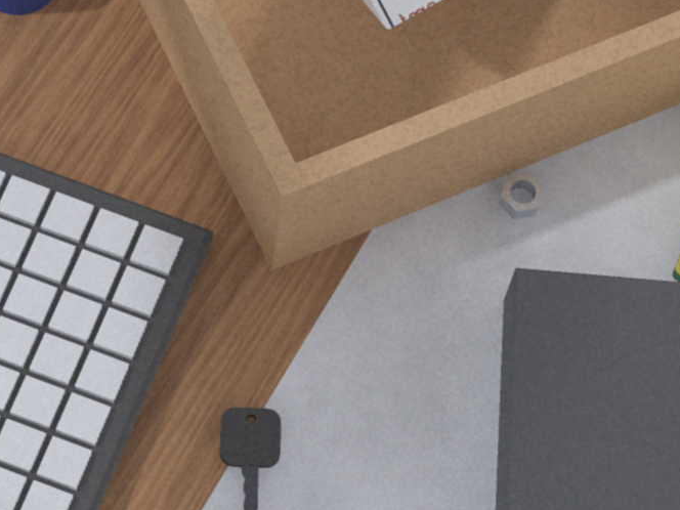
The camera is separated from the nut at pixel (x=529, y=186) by 108.5 cm.
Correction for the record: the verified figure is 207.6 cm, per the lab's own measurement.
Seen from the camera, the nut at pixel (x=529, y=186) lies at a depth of 207.6 cm.
